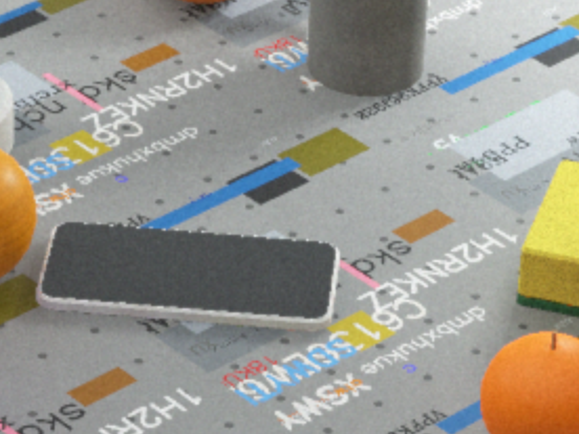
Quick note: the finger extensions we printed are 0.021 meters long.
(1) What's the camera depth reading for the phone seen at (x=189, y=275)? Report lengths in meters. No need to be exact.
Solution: Roughly 1.8 meters.
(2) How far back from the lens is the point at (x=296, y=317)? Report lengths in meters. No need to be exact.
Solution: Depth: 1.8 meters.
